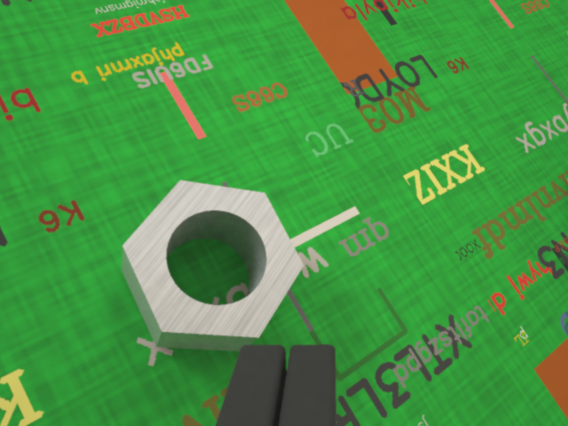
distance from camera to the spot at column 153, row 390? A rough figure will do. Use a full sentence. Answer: Along the camera's viewing axis, the spot at column 153, row 390 is 13 centimeters out.
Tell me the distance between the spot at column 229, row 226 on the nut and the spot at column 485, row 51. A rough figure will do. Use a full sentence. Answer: The direct distance between the spot at column 229, row 226 on the nut and the spot at column 485, row 51 works out to 15 centimeters.
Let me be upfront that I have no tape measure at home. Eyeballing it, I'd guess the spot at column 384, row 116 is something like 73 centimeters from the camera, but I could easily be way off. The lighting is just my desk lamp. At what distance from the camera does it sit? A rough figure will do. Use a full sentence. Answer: Relative to the camera, the spot at column 384, row 116 sits at a depth of 19 centimeters.
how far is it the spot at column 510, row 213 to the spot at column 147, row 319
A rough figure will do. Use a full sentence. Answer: A straight line from the spot at column 510, row 213 to the spot at column 147, row 319 would be 13 centimeters long.
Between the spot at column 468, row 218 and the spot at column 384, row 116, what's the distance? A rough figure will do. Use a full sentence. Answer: The segment joining the spot at column 468, row 218 and the spot at column 384, row 116 has a length of 5 centimeters.
